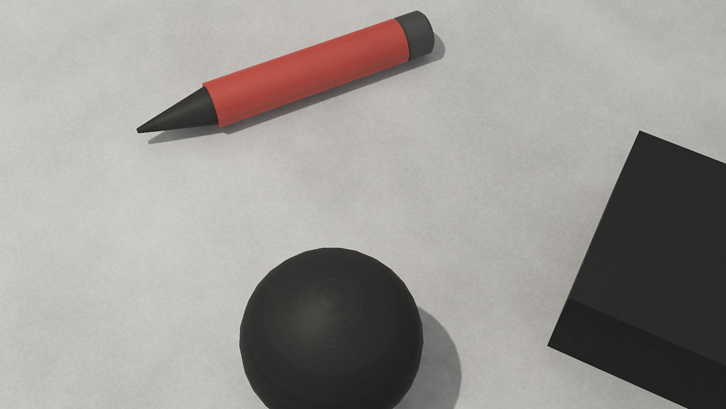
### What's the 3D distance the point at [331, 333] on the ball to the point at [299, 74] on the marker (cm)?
9.3 cm.

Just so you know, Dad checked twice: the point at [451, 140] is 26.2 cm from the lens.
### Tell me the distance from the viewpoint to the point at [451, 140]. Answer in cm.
26.2 cm.

